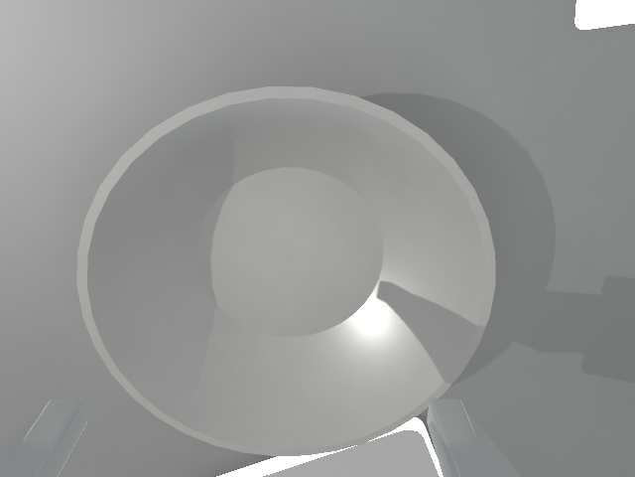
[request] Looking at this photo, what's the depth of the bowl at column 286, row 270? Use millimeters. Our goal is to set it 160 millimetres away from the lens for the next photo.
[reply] 184
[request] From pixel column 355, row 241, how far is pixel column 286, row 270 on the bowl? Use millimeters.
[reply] 29
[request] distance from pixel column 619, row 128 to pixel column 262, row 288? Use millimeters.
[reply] 142
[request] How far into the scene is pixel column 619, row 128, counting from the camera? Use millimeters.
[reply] 172
